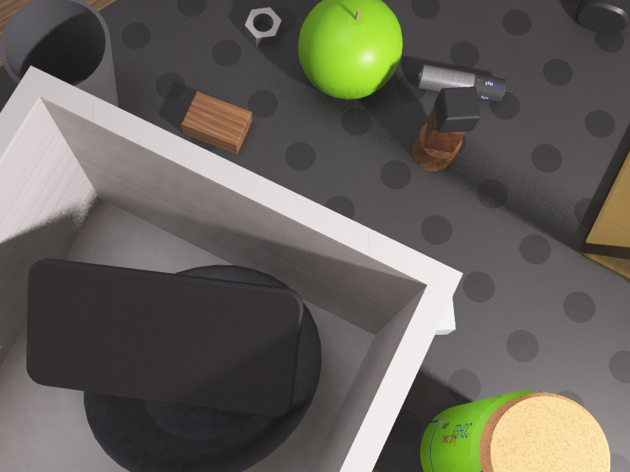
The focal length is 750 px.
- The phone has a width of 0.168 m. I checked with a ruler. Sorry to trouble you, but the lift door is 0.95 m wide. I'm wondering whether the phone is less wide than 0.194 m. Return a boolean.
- True
